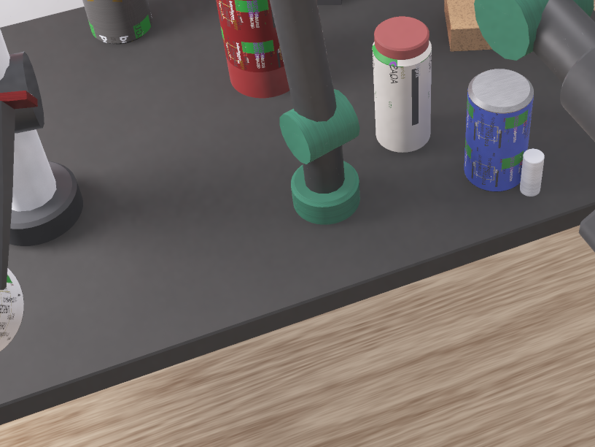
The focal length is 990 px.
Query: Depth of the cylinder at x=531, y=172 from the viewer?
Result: Roughly 40.5 inches.
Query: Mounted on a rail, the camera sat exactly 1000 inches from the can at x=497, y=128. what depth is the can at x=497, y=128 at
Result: I think there's been a mix-up: it looks like 39 inches, not 1000 inches.
